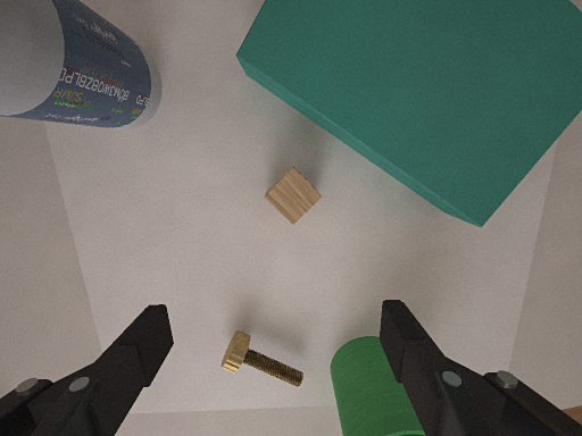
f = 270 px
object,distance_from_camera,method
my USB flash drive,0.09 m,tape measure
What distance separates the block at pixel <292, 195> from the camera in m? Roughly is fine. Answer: 0.17
